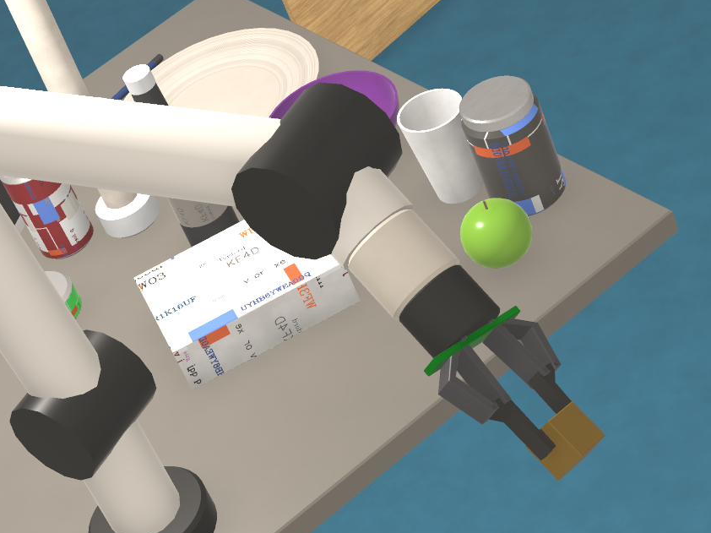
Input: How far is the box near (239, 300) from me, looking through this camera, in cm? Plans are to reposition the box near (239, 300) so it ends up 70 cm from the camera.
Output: Around 212 cm.
